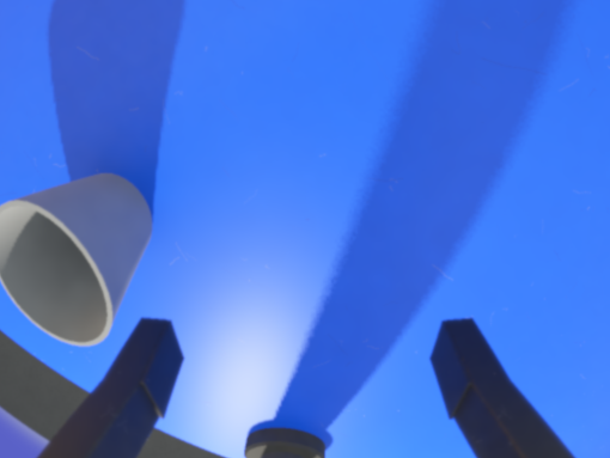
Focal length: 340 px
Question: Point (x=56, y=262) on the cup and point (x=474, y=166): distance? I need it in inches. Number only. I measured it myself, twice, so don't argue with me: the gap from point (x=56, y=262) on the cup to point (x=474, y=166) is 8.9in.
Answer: 8.9

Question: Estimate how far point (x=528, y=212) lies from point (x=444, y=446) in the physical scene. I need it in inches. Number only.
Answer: 10.1

